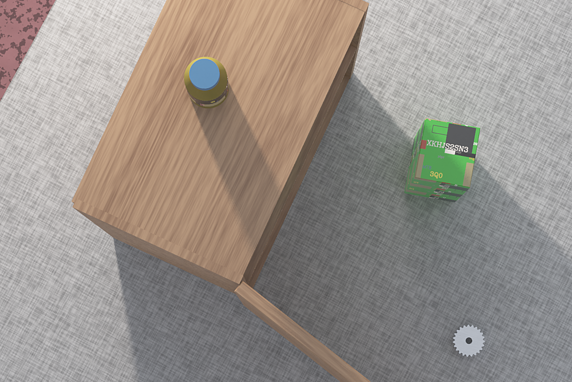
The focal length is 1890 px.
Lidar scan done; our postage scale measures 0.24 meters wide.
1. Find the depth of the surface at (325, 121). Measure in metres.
2.42
